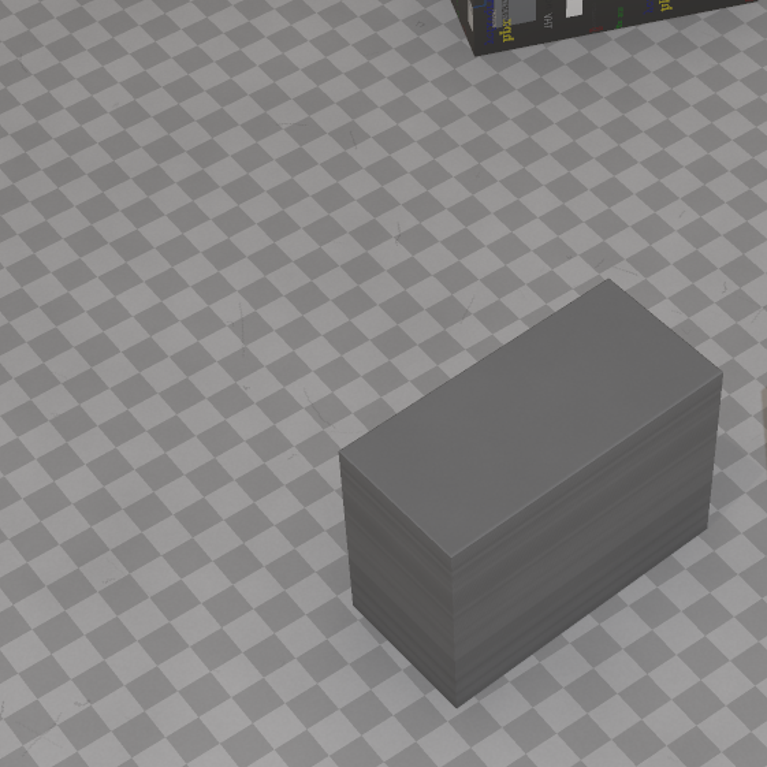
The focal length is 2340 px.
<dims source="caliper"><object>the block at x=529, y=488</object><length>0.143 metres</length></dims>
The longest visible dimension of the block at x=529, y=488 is 0.143 metres.
